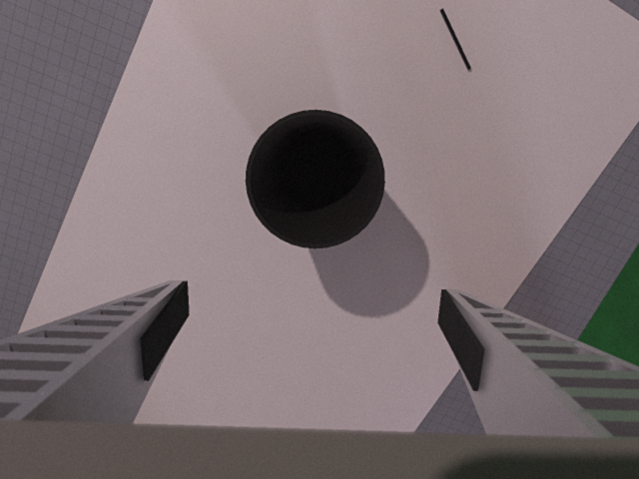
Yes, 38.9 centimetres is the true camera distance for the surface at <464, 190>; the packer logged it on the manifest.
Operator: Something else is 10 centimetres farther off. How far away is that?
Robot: That comes to 48.9 centimetres.
